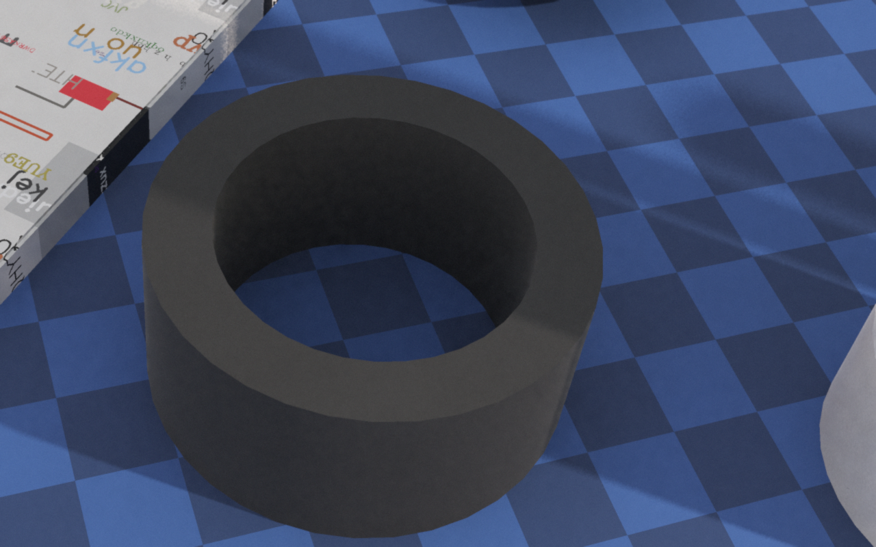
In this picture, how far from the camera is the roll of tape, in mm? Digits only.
386
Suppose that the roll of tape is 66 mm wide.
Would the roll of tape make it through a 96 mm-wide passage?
yes
